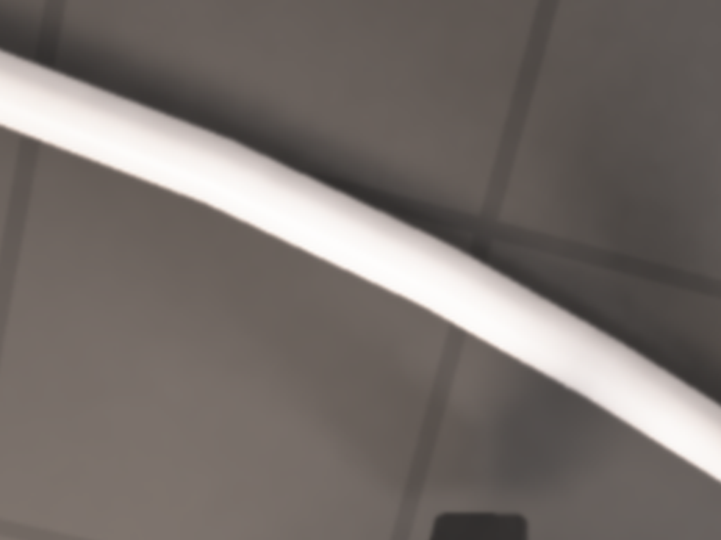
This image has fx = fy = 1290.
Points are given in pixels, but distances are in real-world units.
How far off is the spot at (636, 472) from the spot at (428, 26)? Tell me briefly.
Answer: Around 5 cm, point to point.
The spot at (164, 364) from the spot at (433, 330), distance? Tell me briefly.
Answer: I get 3 cm.
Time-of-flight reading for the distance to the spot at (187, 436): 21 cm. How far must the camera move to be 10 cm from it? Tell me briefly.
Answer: Going by the figure you gave, it's 11 cm.
